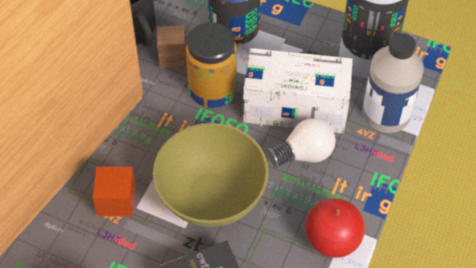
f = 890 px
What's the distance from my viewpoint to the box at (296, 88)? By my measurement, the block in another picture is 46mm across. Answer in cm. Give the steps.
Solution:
Real span: about 12.8 cm
Endpoints: (245, 84), (349, 96)
Span in the image = sqrt((349 - 245)^2 + (96 - 84)^2) = 105 px
Depth = focal length * real span / span in the image = 890 * 12.8 / 105 = 108.5 cm
